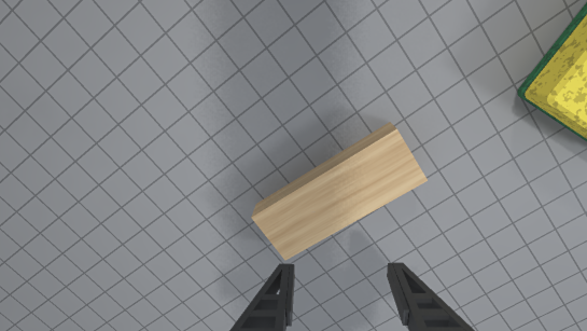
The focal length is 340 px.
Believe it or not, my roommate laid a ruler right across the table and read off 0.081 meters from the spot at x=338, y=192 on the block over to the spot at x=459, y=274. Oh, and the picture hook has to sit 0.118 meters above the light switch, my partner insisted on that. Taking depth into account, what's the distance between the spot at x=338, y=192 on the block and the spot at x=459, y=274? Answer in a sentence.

Measured point to point, the spot at x=338, y=192 on the block and the spot at x=459, y=274 are 0.081 meters apart.

